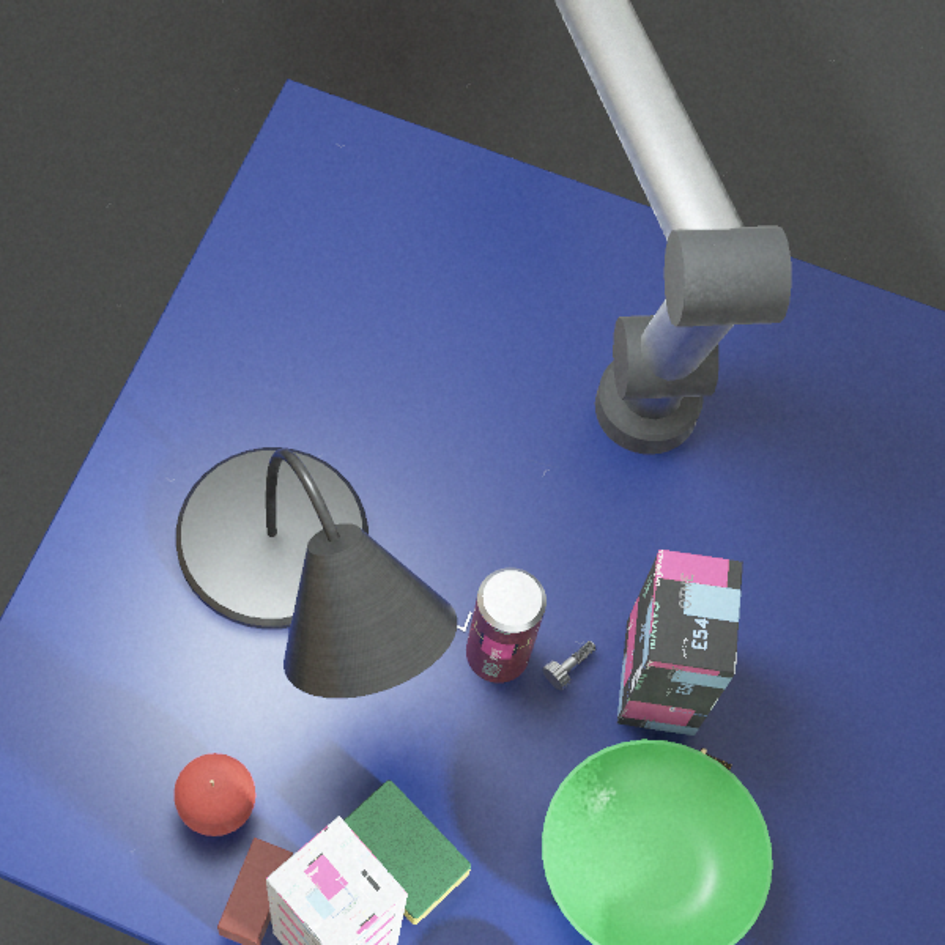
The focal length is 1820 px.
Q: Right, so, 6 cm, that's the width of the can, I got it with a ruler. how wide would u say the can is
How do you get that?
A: Real span = 6.0 cm, as given
There's nothing to calculate: the width is 6.0 cm.
